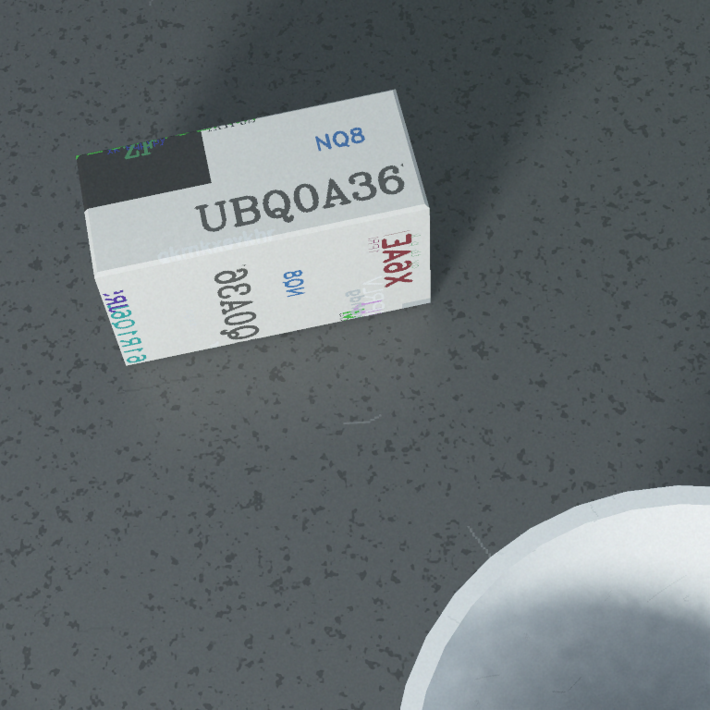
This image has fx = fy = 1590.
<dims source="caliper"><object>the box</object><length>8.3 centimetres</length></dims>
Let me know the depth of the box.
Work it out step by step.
Physical size ~ 8.3 cm (your figure)
Edges: (92, 262), (424, 193)
Size in pixels = sqrt((424 - 92)**2 + (262 - 193)**2) = 339 px
Depth = focal length * physical size / size in pixels = 1590 * 8.3 / 339 = 38.9 cm
